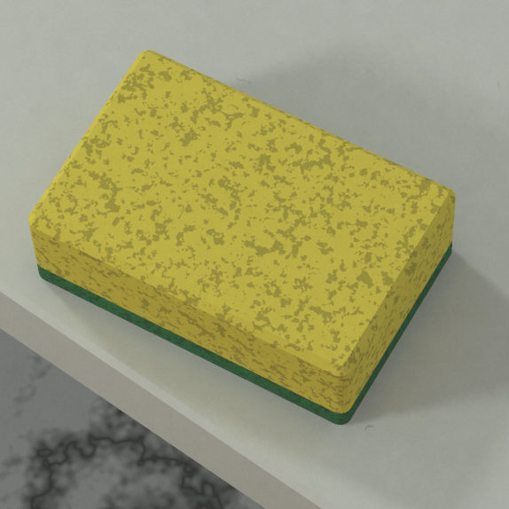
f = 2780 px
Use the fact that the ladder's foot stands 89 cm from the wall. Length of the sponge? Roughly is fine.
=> 10 cm.
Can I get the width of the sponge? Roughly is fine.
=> 7 cm.
